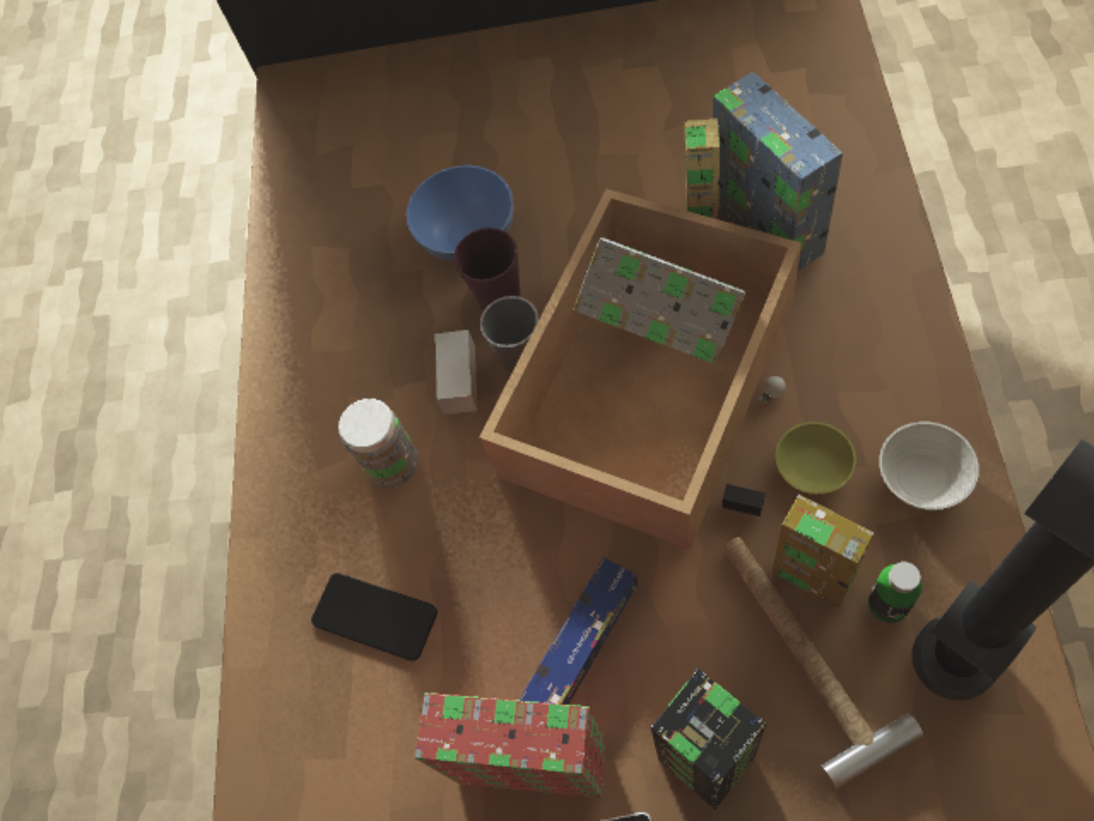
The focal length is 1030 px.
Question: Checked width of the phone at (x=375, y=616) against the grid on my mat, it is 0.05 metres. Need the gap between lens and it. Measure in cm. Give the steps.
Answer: Physical size ≈ 5.0 cm (your figure)
Opposite edges: (364, 644), (383, 589)
Apparent size = √((383 − 364)² + (644 − 589)²) = 58 px
Depth = focal length × physical size ÷ apparent size = 1030 × 5.0 ÷ 58 = 88.8 cm
